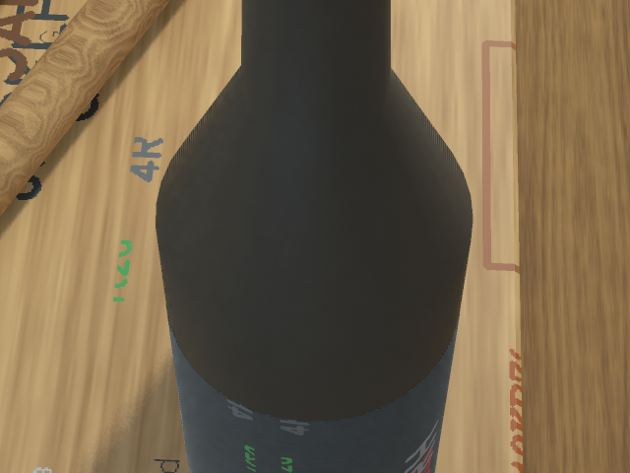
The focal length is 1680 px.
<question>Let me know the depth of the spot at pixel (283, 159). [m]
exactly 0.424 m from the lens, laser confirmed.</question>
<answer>0.424 m</answer>
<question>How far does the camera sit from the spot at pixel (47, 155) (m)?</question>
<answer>0.749 m</answer>
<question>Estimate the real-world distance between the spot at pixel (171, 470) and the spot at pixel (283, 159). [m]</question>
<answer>0.284 m</answer>
